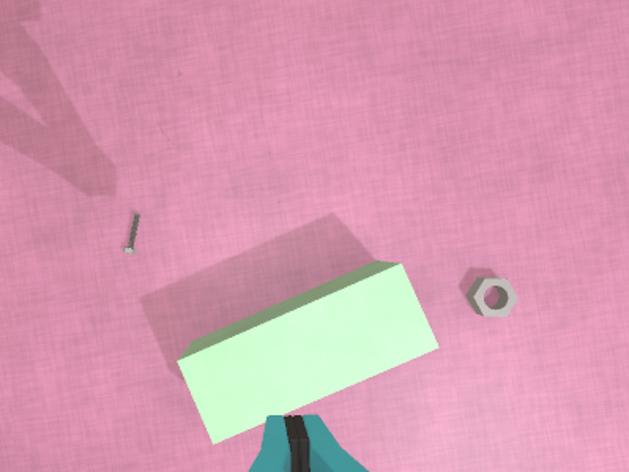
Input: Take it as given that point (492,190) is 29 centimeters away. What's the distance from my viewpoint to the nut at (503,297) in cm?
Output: 28.4 centimeters
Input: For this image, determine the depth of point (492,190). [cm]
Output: 29 centimeters
